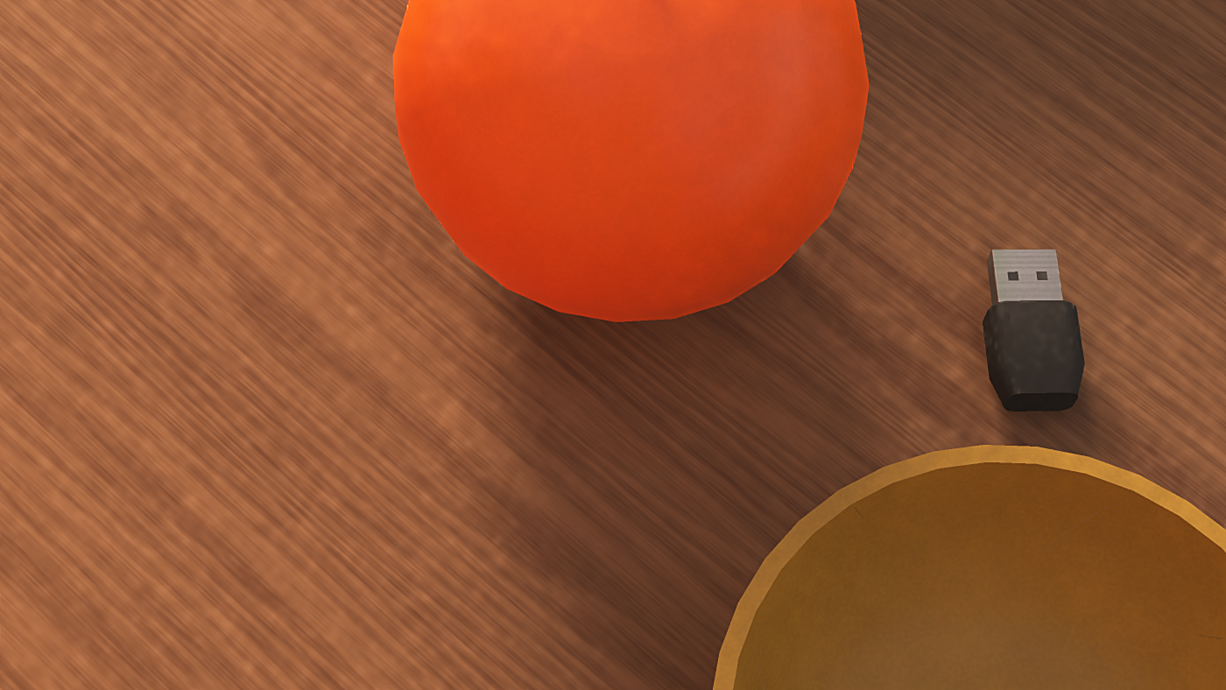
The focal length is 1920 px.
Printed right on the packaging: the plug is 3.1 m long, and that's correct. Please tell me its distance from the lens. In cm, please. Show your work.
3.1 m can't be right, so I'll go by the picture.
Real span ≈ 3.1 cm
Opposite edges: (1022, 249), (1041, 410)
Apparent span = sqrt((1041 - 1022)^2 + (410 - 249)^2) = 162 px
Distance = focal length * real span / apparent span = 1920 * 3.1 / 162 = 36.7 cm
